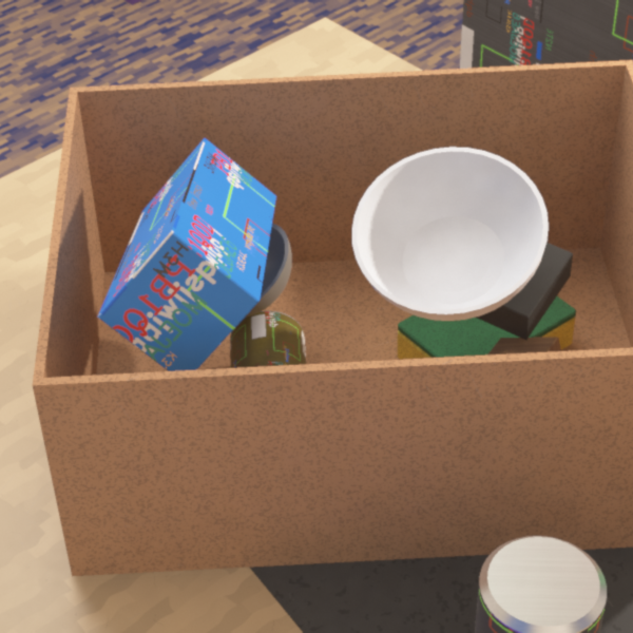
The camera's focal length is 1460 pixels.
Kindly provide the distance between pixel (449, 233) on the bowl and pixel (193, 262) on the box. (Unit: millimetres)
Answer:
202 millimeters
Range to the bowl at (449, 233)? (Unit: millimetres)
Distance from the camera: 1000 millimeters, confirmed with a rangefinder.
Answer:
1000 millimeters
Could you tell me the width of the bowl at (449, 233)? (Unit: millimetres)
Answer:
126 millimeters
